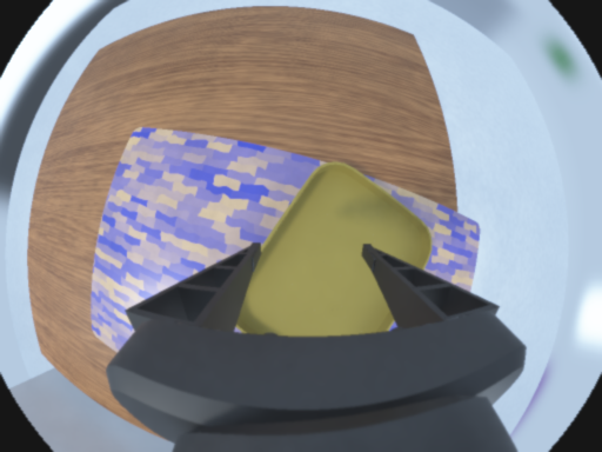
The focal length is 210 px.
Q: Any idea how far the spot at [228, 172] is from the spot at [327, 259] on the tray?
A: 17.9 centimetres
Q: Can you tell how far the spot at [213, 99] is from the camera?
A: 28.2 centimetres
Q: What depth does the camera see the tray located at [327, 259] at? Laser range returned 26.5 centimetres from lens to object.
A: 26.5 centimetres
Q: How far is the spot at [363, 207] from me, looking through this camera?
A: 27.6 centimetres
